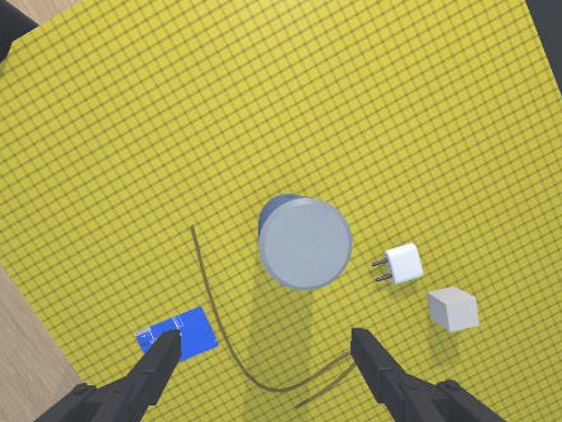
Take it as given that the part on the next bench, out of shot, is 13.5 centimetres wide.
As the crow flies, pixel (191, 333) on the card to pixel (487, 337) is 36 centimetres.
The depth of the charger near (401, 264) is 30.5 centimetres.
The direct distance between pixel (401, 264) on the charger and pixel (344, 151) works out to 14 centimetres.
